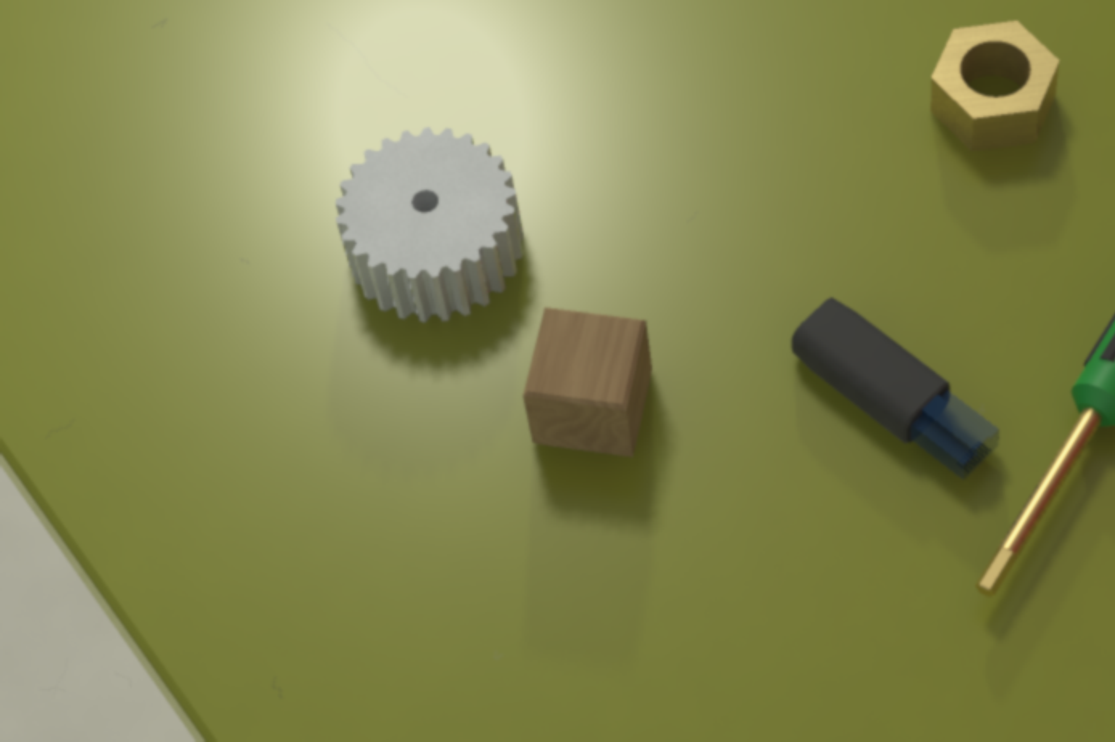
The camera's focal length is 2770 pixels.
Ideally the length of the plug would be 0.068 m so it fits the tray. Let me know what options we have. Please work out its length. Maybe 0.049 m.
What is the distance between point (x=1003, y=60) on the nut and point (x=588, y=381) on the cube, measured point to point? Roughly 0.133 m.
